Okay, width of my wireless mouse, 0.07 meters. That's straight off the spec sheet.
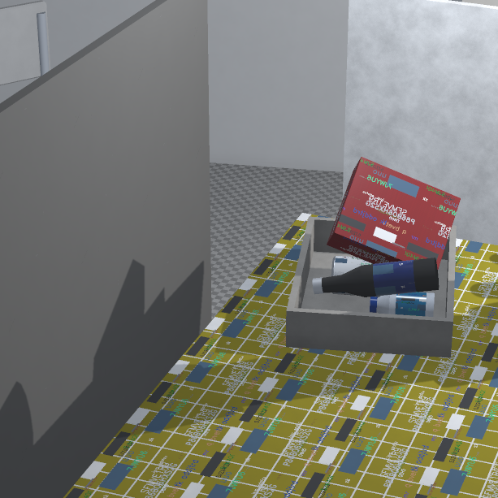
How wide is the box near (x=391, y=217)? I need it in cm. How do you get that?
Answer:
Depth: about 283.5 cm
Edges: (342, 201), (447, 239)
Span in pixels = sqrt((447 - 342)^2 + (239 - 201)^2) = 112 px
Focal length: about 1500 px
Physical span = depth * span in pixels / focal length = 283.5 * 112 / 1500 = 21.2 cm
